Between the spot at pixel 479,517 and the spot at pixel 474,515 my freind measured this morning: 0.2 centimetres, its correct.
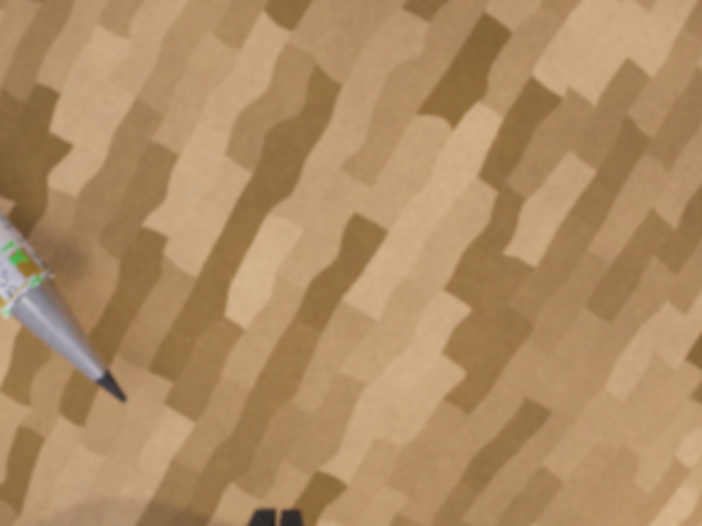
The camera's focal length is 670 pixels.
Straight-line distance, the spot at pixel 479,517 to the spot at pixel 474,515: 0.2 centimetres.
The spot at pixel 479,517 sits 20.5 centimetres from the camera.
